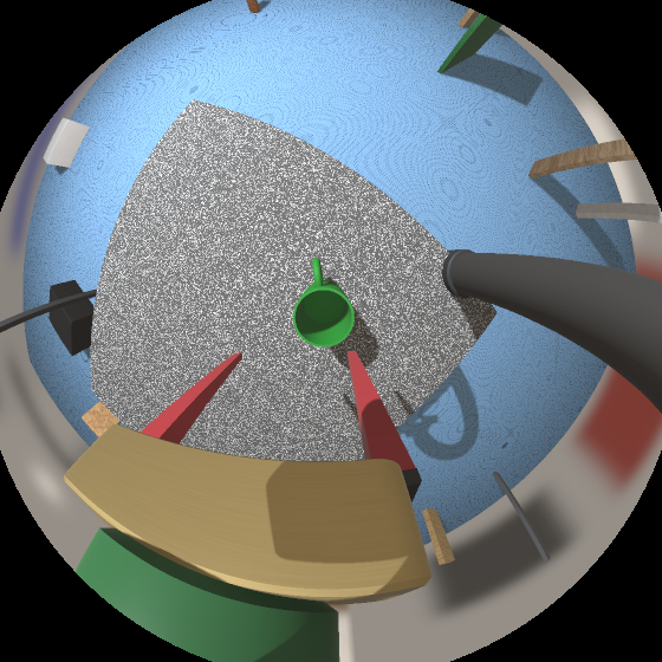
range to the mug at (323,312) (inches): 14.3
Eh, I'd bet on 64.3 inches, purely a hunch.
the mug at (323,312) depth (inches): 14.3
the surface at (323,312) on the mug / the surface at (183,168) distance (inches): 15.8
